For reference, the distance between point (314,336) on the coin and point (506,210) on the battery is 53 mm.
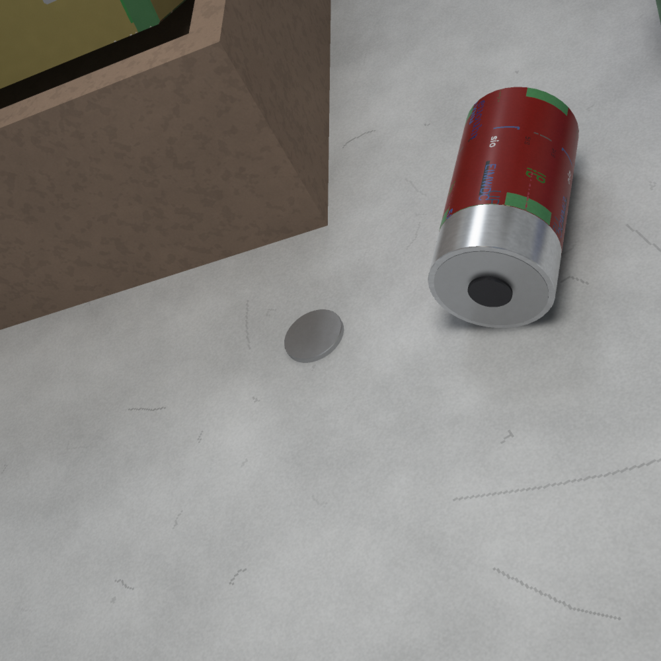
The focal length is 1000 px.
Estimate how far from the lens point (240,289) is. 237 mm.
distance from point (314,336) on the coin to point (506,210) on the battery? 53 mm.
